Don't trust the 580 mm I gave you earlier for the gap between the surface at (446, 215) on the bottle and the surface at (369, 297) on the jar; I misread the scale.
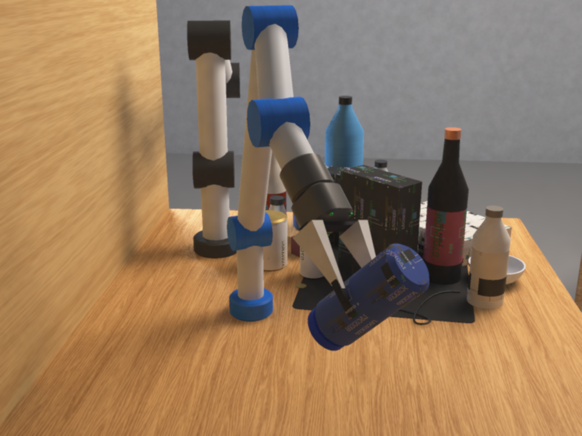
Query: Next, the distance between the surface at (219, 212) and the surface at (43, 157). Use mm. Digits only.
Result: 481
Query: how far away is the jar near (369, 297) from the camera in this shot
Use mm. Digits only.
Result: 747
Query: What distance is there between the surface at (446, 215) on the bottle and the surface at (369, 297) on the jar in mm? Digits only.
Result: 615
